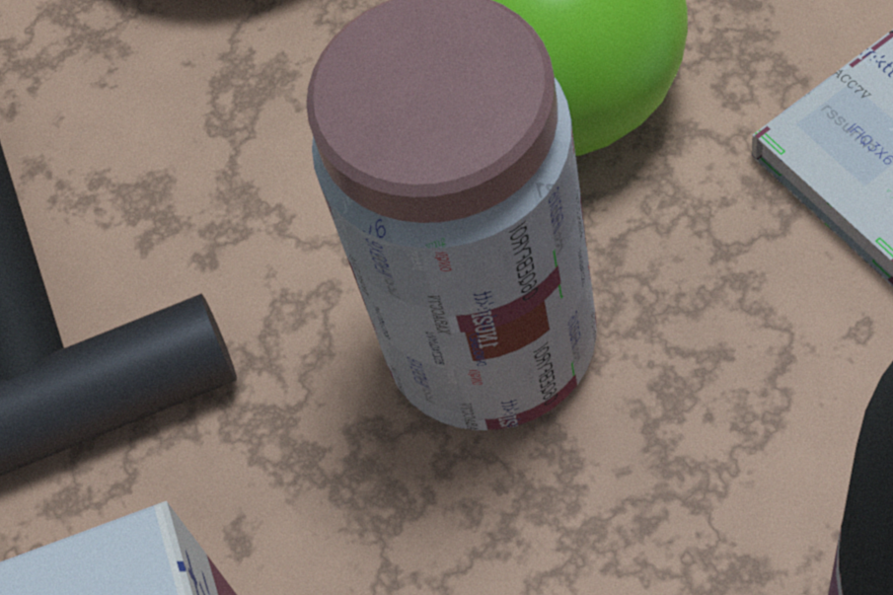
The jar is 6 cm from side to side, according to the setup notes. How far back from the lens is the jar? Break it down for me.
Actual span = 6.0 cm, as given
Endpoints: (346, 253), (575, 167)
Span in pixels = √((575 - 346)² + (253 - 167)²) = 245 px
Focal length ≈ 1720 px
Depth = focal length × actual span / span in pixels = 1720 × 6.0 / 245 = 42.1 cm
